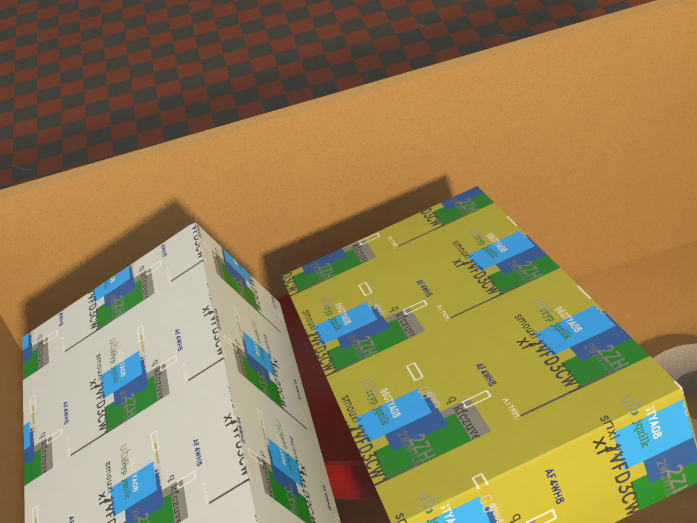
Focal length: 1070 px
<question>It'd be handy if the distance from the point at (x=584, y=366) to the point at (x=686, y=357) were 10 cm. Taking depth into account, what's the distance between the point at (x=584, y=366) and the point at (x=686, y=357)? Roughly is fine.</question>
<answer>22 cm</answer>
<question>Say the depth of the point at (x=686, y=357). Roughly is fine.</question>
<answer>55 cm</answer>
